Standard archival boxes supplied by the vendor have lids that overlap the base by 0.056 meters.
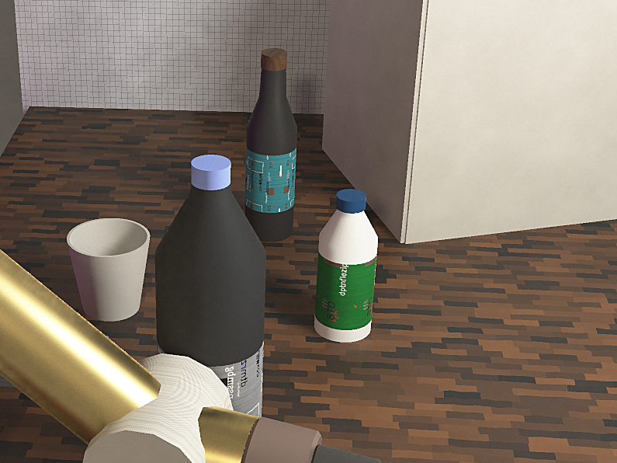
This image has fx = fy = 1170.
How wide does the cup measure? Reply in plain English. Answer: Somewhere near 0.075 meters.
